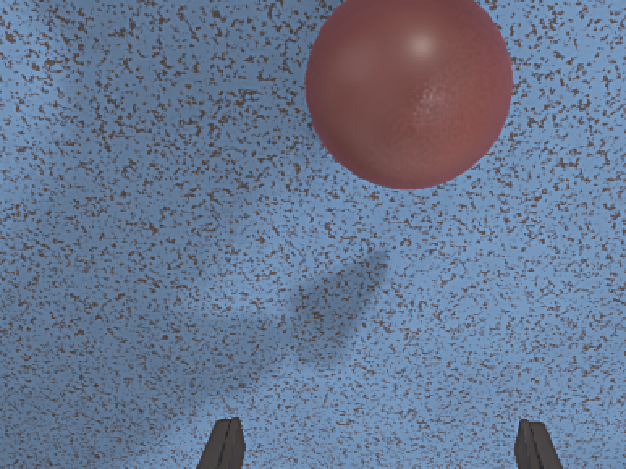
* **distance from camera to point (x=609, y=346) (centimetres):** 24.1
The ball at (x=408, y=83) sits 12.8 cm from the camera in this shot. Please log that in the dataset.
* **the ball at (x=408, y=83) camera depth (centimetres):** 12.8
